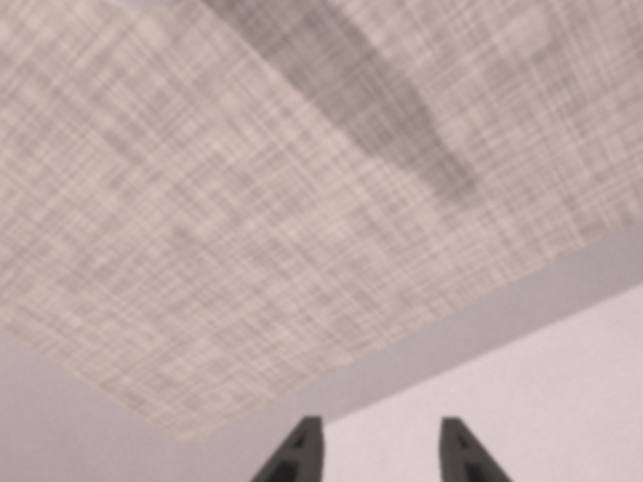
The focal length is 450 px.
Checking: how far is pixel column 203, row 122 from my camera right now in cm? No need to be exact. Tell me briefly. The depth of pixel column 203, row 122 is 35 centimeters.
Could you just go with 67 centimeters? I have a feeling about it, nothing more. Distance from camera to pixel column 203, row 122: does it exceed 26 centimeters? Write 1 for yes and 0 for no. 1
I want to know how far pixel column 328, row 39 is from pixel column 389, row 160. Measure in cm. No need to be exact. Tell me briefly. The 3D distance between pixel column 328, row 39 and pixel column 389, row 160 comes to 9 centimeters.
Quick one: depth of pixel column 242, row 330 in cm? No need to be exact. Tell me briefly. The z-distance from the camera to pixel column 242, row 330 is 46 centimeters.
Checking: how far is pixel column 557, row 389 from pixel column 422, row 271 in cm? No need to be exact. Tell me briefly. Straight-line distance, pixel column 557, row 389 to pixel column 422, row 271: 23 centimeters.
